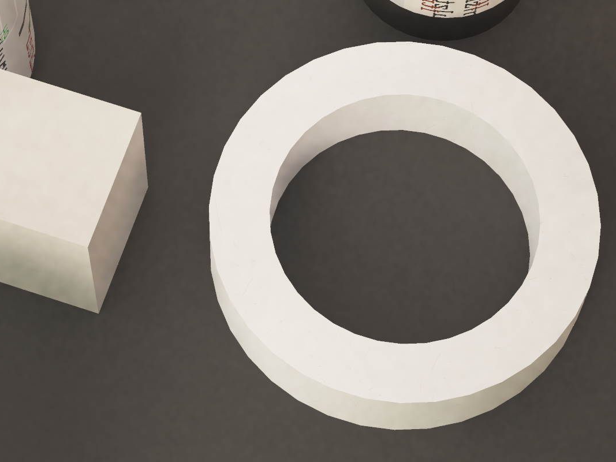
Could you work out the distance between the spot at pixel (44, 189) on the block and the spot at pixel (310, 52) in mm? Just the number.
111
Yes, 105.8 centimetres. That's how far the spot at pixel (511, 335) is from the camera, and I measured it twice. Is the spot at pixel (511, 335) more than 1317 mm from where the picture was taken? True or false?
False.
